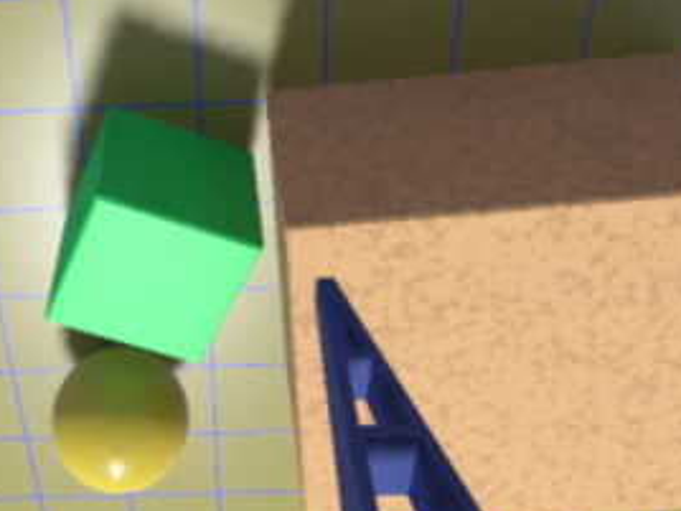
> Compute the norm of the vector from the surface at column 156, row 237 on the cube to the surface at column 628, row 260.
About 0.106 meters
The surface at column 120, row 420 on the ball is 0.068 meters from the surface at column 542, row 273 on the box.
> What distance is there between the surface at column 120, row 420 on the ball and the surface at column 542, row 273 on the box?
0.068 meters
